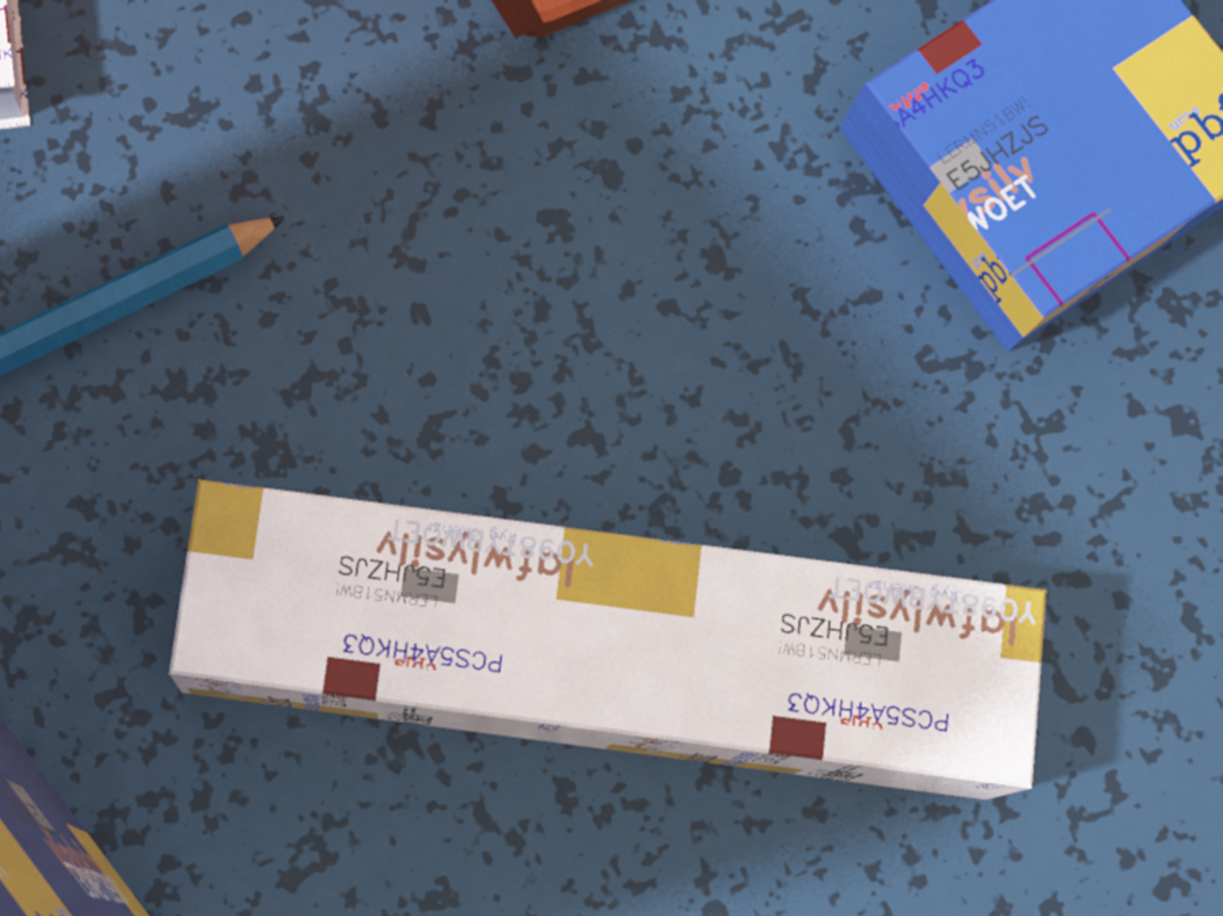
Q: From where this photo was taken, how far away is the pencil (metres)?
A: The depth of the pencil is 0.504m.
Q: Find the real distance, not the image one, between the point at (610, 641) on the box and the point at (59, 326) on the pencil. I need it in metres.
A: A straight line from the point at (610, 641) on the box to the point at (59, 326) on the pencil would be 0.155m long.
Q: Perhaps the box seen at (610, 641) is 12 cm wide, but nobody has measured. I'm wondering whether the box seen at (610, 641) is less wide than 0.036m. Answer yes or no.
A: No.
